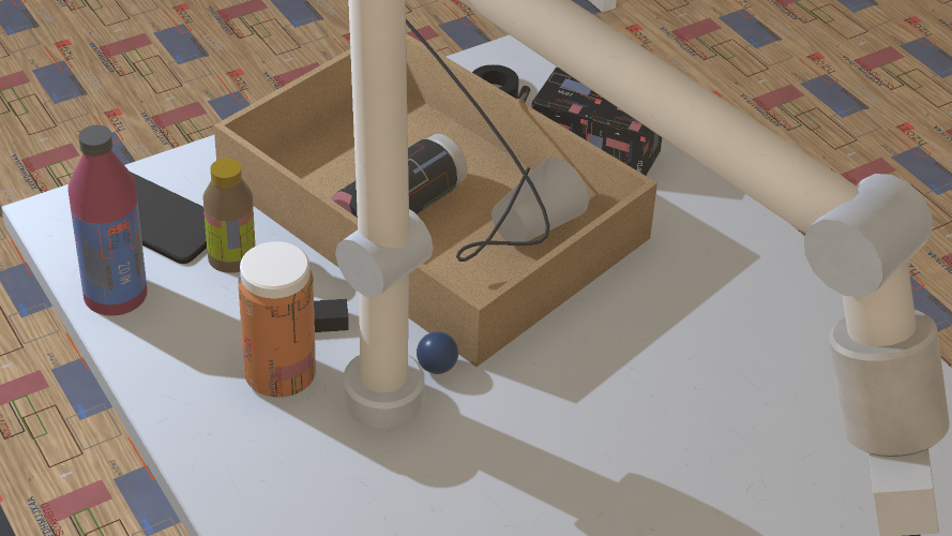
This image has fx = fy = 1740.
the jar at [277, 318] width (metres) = 0.07
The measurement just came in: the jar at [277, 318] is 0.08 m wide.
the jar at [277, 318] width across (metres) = 0.08
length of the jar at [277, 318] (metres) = 0.18
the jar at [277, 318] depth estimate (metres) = 1.9
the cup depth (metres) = 2.15
